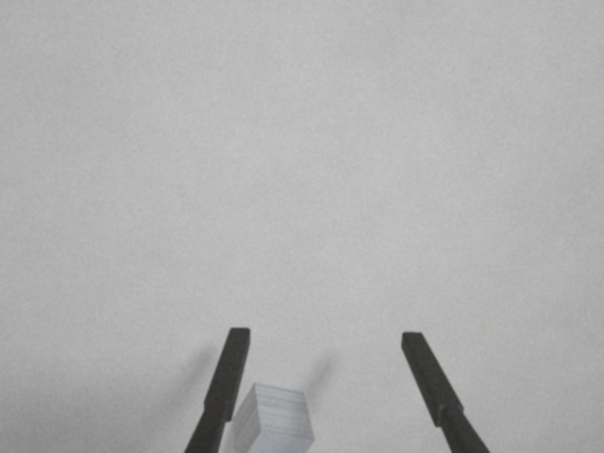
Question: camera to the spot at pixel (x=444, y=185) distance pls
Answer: 19.5 cm

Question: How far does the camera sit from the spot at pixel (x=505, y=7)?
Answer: 16.3 cm

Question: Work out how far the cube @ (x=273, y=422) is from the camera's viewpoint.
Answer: 21.2 cm

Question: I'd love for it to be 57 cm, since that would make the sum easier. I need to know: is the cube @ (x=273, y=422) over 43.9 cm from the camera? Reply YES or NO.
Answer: NO

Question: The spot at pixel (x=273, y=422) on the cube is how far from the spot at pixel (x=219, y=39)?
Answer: 17.3 cm

